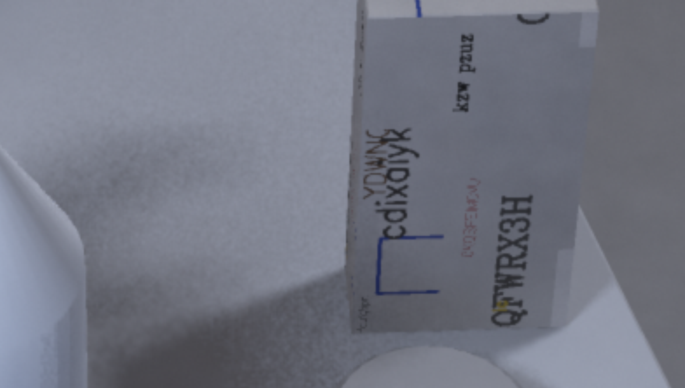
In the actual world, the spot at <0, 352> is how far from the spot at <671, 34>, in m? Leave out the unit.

1.83

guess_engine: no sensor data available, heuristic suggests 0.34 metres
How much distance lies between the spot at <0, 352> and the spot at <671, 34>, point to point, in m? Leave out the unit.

1.83

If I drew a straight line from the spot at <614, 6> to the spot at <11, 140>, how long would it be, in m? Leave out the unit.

1.45

